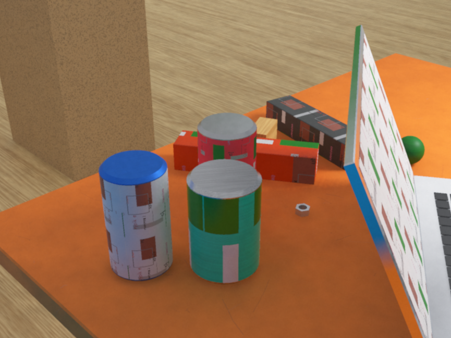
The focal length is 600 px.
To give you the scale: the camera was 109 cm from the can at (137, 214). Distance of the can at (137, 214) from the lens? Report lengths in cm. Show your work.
Distance from the camera = 109.0 cm (as stated)
No estimate is needed, so the answer is 109.0 cm.
